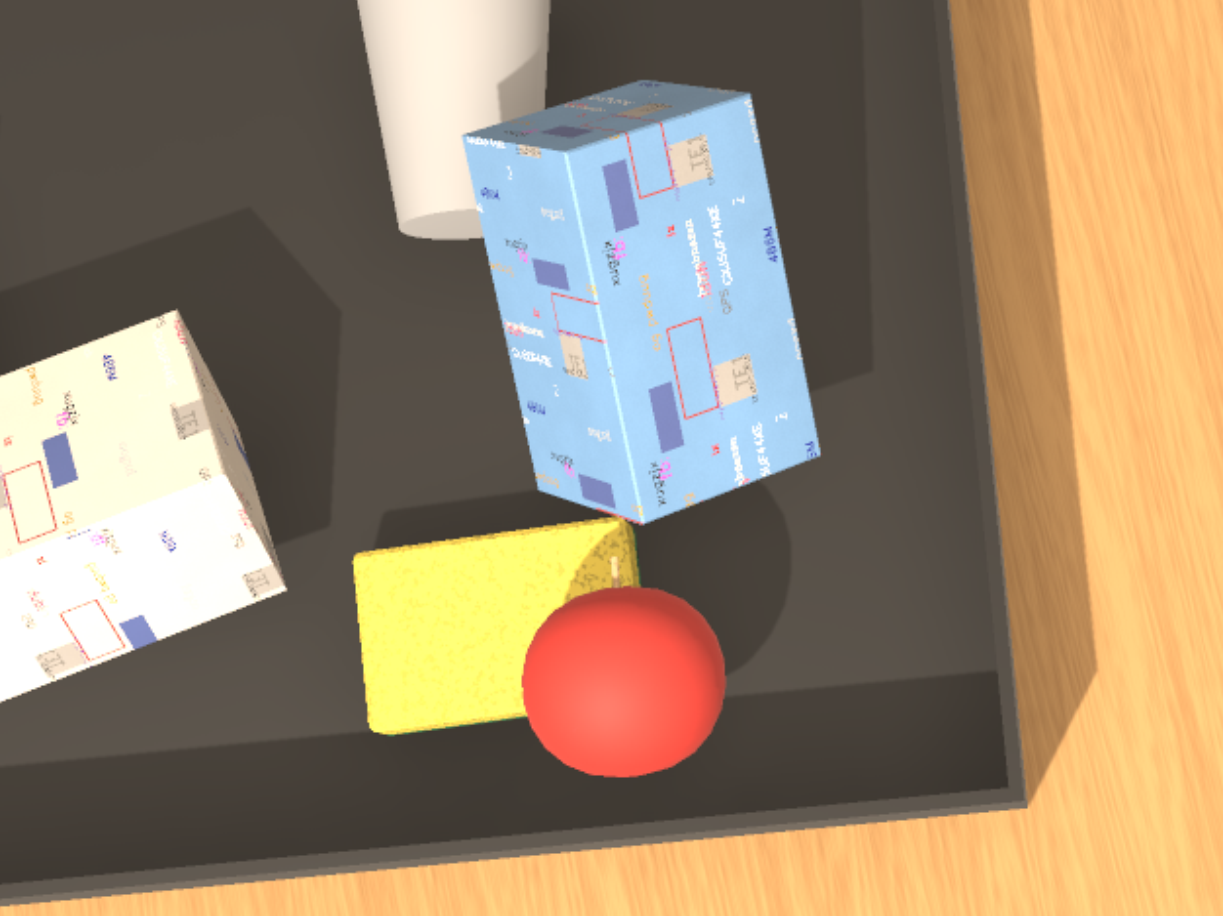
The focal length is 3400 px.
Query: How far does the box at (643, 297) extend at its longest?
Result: 14 cm or so.
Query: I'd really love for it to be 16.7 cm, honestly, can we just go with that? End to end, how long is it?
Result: I make the box at (643, 297) about 14 cm.
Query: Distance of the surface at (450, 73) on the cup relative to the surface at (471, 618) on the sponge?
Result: Estimated: 18.5 cm.
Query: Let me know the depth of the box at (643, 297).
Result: The box at (643, 297) sits about 108.9 cm away.
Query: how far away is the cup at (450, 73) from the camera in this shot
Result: Roughly 115.6 cm.
